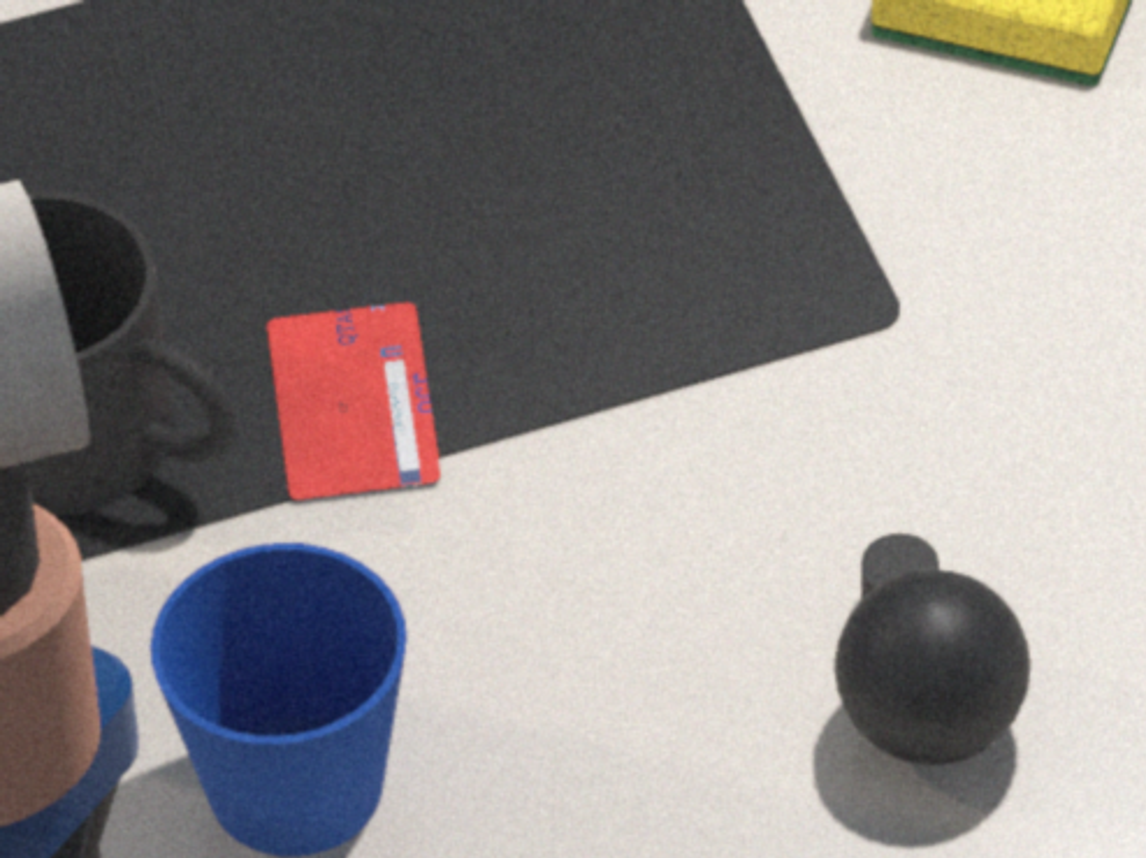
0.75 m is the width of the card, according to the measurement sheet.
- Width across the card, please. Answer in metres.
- 0.75 m can't be right. It looks like about 0.05 m.
